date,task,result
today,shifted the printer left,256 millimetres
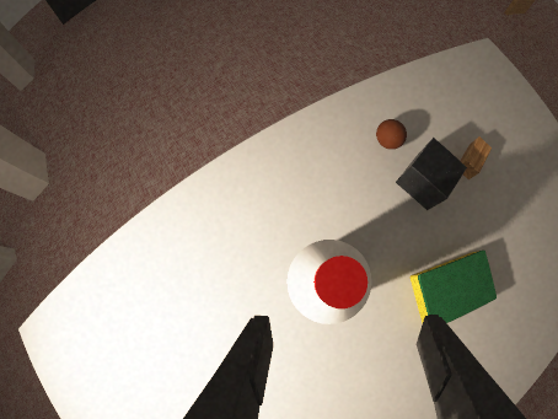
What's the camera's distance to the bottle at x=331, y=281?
roughly 146 millimetres
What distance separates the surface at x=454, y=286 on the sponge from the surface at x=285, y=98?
roughly 1041 millimetres
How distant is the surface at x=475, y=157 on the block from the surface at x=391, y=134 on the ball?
roughly 136 millimetres
